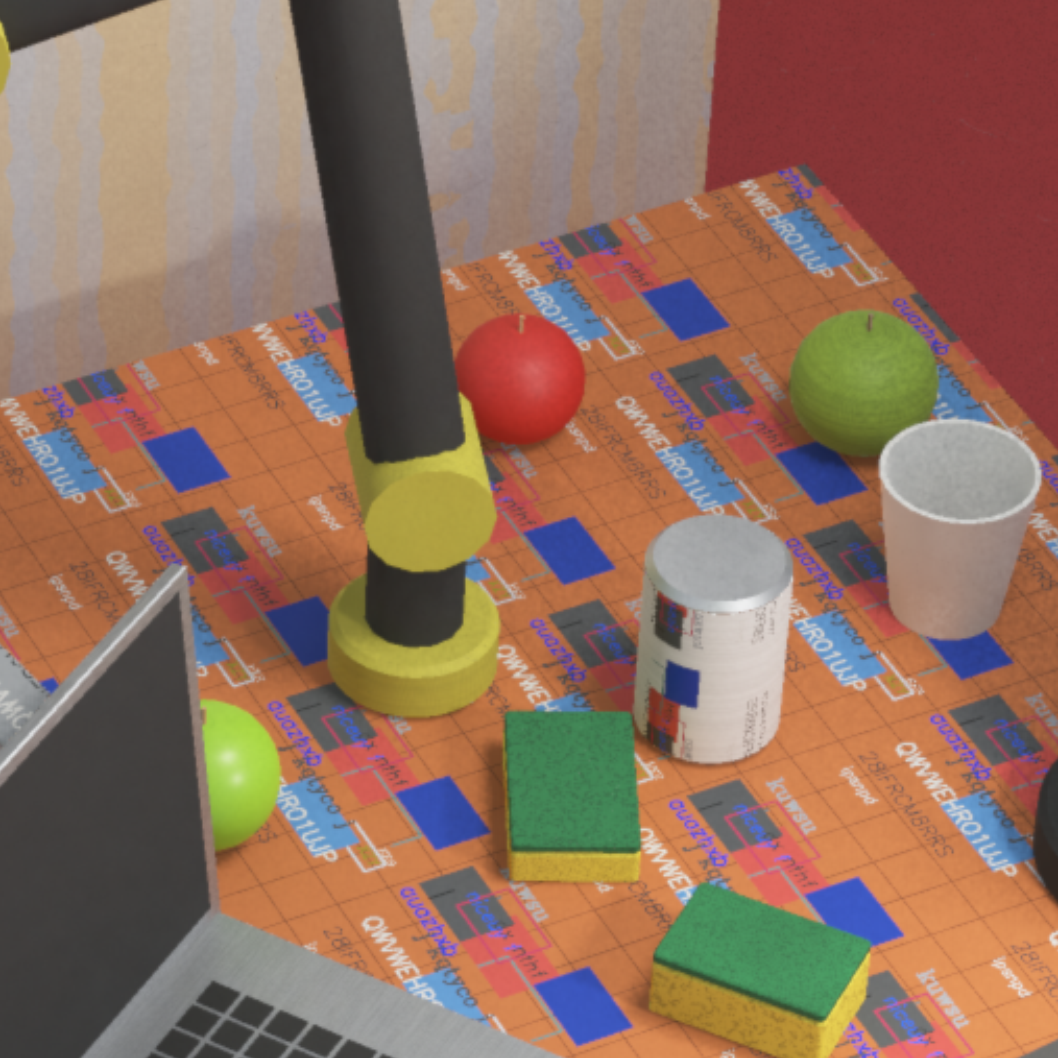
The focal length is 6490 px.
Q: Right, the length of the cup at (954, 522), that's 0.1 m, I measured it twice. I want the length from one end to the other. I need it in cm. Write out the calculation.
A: Physical span ~ 10.0 cm (from the question)
There's nothing to calculate: the length is 10.0 cm.
